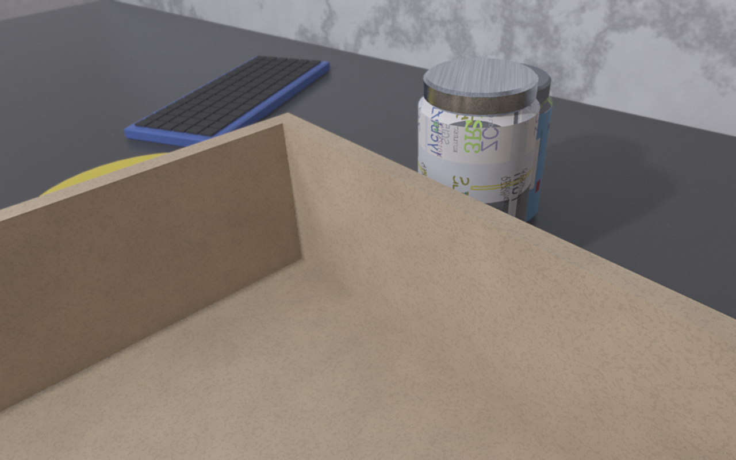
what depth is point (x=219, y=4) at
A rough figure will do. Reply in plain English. About 113 cm.
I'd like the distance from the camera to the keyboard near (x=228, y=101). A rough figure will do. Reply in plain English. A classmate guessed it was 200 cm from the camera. 72 cm, roughly.
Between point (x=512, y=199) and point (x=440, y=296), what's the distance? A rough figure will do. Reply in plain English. Just about 9 cm.
